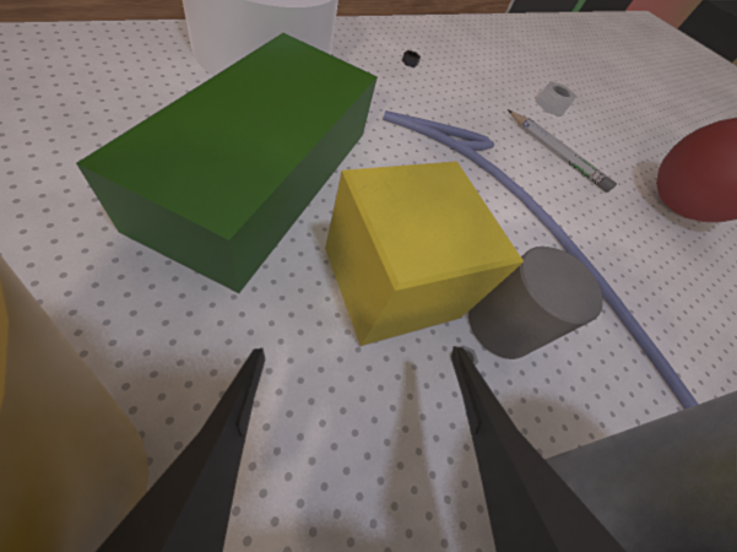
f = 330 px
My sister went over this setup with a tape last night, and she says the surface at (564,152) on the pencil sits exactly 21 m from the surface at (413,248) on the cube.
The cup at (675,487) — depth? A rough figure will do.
6cm

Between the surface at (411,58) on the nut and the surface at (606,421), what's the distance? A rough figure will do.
28cm

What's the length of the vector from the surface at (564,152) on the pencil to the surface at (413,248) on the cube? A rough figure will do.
I think there's been a mix-up: it looks like 21cm, not 21 m.

